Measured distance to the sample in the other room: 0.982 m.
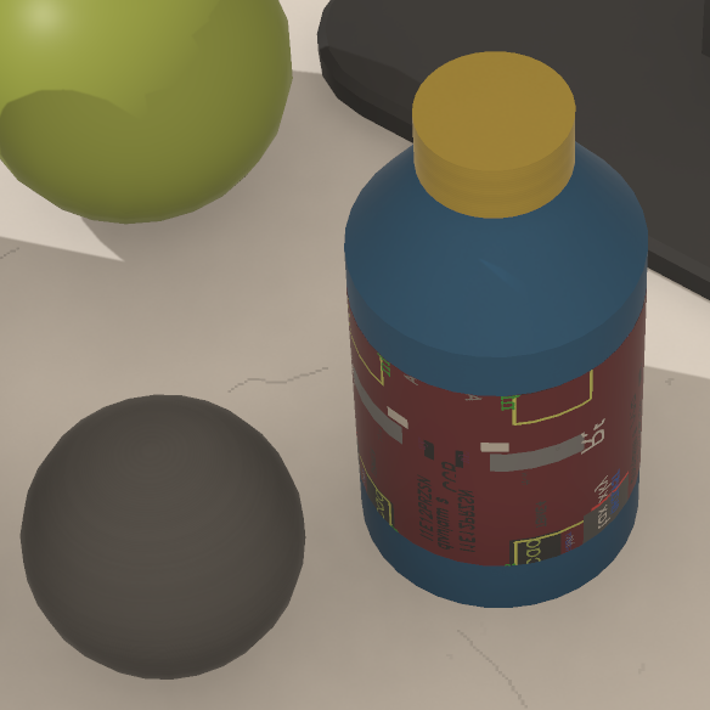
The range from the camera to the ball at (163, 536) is 0.652 m.
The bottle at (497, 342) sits 0.636 m from the camera.
